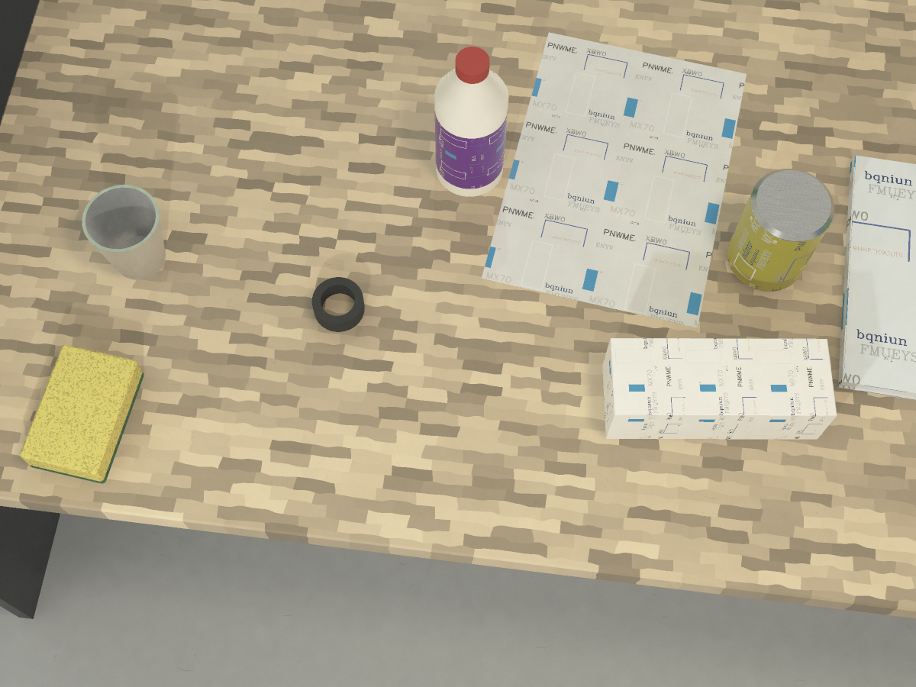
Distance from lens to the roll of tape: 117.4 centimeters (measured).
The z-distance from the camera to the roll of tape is 117.4 centimeters.
